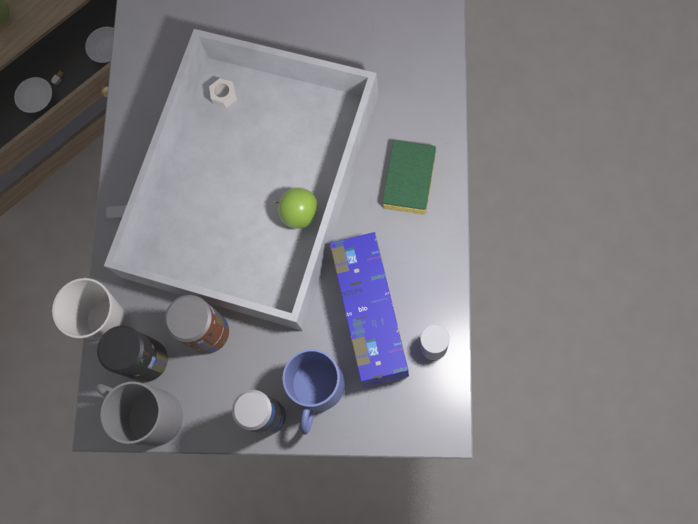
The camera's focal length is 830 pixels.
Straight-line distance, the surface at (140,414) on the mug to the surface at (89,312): 0.179 meters.
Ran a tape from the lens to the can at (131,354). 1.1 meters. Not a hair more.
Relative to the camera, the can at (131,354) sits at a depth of 1.1 meters.
